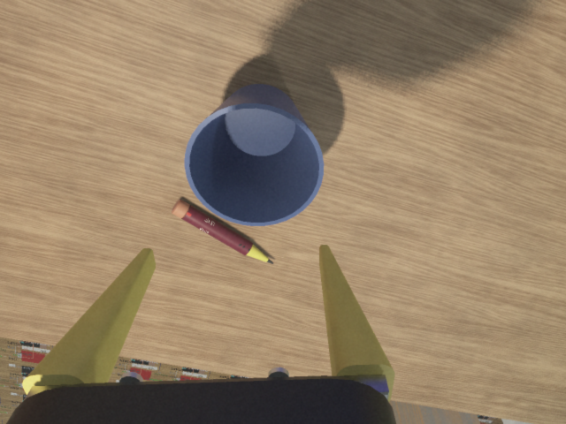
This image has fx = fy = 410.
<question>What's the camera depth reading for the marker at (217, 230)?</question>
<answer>~36.9 cm.</answer>
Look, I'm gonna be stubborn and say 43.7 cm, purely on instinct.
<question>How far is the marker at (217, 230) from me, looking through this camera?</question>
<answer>~36.9 cm.</answer>
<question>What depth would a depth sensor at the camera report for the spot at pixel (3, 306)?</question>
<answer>~43.9 cm.</answer>
